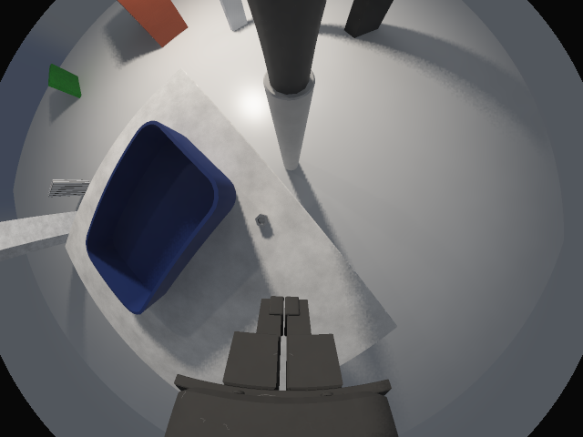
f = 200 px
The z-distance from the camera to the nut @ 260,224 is 32 centimetres.
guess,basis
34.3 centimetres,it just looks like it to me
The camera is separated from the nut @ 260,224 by 32 centimetres.
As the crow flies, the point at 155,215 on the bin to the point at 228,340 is 29.9 centimetres.
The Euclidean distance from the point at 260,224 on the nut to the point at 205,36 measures 182.5 centimetres.
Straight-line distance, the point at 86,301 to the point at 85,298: 5.3 centimetres.
